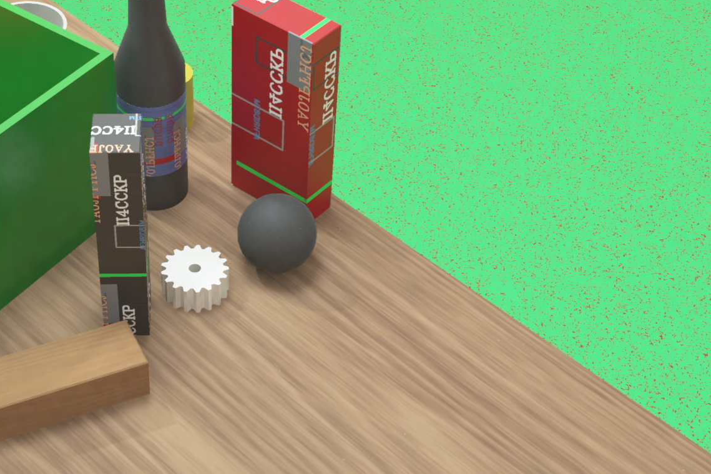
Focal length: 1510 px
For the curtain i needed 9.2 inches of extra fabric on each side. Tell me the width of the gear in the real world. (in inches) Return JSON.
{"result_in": 2.1}
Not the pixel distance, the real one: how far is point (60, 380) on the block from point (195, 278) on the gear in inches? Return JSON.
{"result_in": 6.2}
